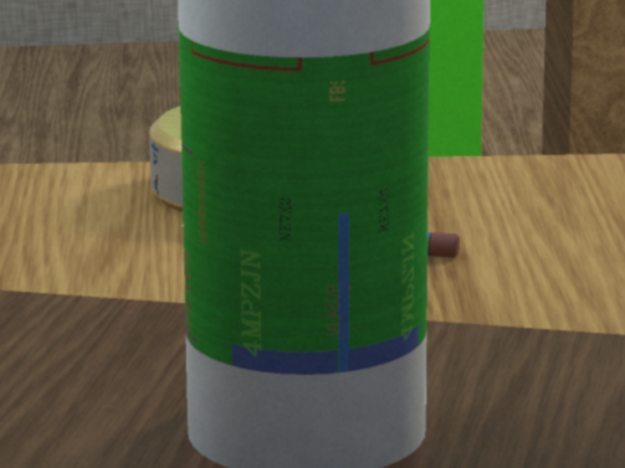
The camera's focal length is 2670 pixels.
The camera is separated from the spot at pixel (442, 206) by 48.5 inches.
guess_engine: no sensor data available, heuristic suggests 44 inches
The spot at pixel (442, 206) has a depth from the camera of 48.5 inches.
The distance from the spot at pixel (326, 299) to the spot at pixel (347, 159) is 2 inches.
